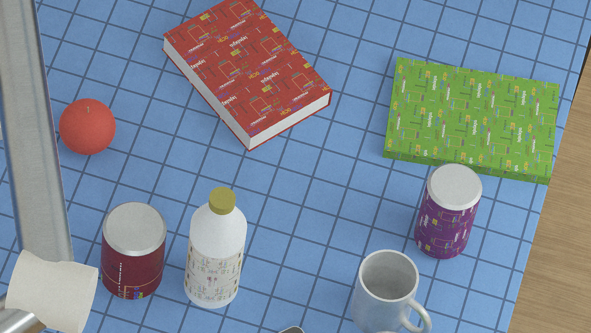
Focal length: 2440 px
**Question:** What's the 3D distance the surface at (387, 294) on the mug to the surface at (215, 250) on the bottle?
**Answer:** 0.25 metres

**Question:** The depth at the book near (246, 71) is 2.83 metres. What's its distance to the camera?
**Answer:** 2.83 metres

